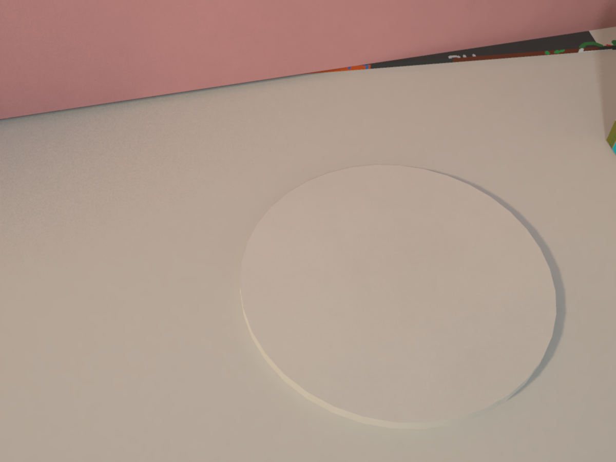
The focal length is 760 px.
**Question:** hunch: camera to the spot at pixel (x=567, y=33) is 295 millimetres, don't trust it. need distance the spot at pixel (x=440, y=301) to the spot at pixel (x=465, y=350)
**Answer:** 18 millimetres.

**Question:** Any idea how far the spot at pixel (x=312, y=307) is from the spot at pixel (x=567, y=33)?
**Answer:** 185 millimetres.

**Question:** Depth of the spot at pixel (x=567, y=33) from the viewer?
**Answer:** 332 millimetres.

